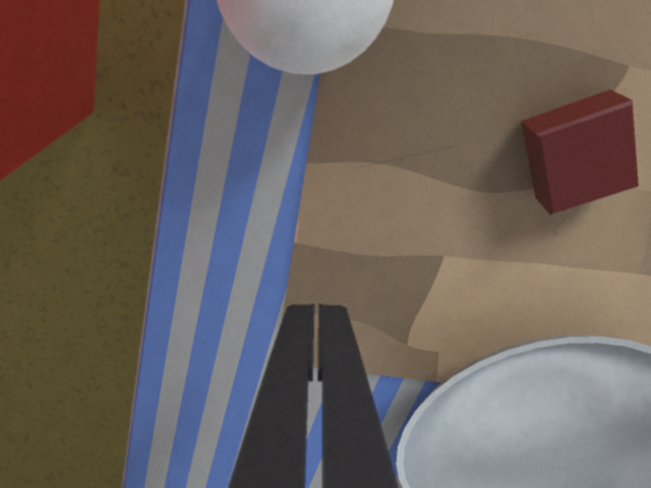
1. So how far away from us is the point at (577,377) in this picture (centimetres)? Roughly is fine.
22
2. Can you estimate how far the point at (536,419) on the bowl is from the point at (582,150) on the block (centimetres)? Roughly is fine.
14
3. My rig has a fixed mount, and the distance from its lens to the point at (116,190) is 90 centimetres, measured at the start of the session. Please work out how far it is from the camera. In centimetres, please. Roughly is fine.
90
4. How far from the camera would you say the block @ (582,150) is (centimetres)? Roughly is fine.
15
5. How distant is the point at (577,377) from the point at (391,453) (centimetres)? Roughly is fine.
9
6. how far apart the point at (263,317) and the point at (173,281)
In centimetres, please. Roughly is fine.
4
